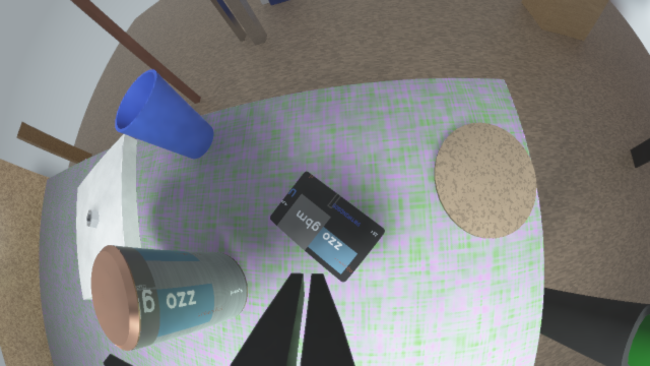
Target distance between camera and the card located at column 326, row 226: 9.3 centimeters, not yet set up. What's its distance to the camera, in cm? ~19.2 cm
